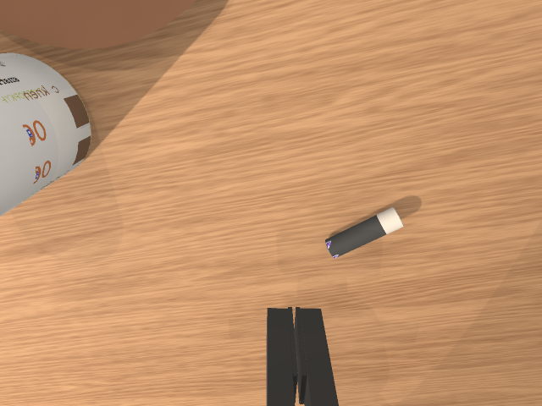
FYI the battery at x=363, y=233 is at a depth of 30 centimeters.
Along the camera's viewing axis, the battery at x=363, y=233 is 30 centimeters out.
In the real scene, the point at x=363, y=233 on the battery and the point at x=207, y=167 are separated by 15 centimeters, point to point.
